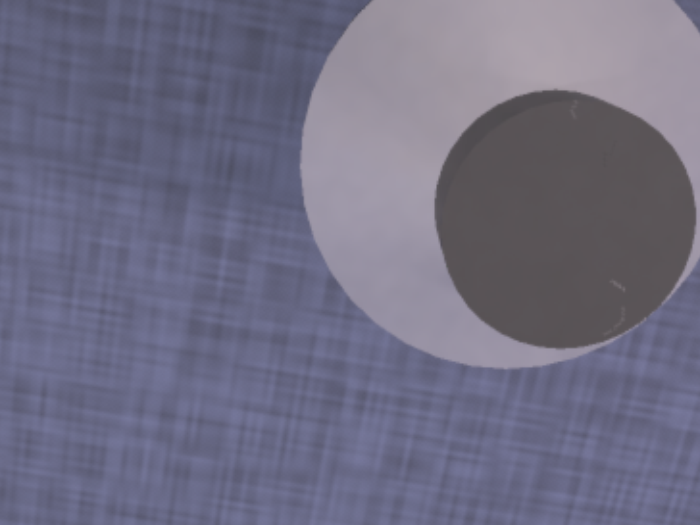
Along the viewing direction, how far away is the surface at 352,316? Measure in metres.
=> The z-distance from the camera to the surface at 352,316 is 0.266 m.
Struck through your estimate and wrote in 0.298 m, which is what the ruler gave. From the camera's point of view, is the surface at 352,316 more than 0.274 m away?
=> yes
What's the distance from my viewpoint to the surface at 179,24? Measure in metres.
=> The z-distance from the camera to the surface at 179,24 is 0.276 m.
